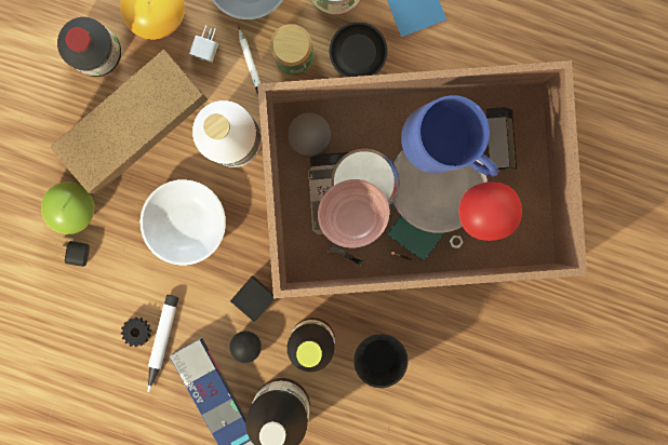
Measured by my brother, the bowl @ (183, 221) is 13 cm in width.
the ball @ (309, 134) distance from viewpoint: 242 cm
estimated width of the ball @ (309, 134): 6 cm
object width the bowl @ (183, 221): 13 cm
